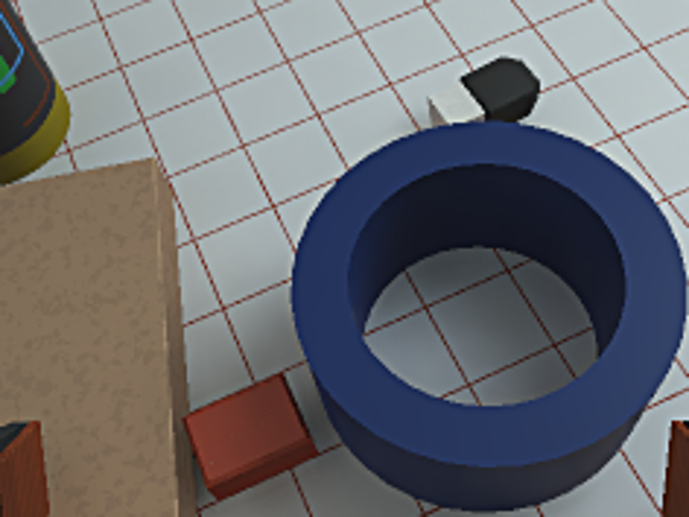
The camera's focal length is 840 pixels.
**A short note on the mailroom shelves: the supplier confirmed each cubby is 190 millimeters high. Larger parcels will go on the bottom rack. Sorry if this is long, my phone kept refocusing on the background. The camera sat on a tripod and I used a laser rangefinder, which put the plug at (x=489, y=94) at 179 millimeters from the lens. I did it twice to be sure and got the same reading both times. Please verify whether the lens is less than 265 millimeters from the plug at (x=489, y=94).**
Yes.

